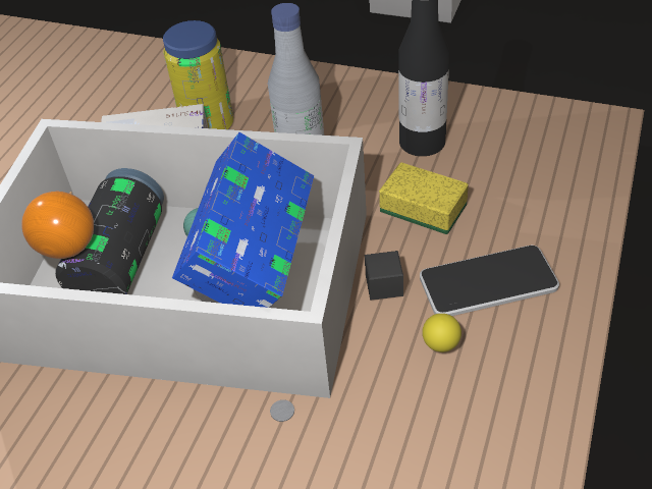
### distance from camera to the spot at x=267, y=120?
Approx. 1.165 metres

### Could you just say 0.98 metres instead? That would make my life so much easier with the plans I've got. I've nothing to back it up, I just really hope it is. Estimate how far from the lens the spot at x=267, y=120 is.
Approx. 1.165 metres

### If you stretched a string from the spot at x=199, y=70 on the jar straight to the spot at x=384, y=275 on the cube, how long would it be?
Approx. 0.365 metres

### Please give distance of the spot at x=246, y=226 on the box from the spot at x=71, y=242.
Approx. 0.18 metres

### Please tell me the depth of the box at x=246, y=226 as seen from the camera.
Approx. 0.841 metres

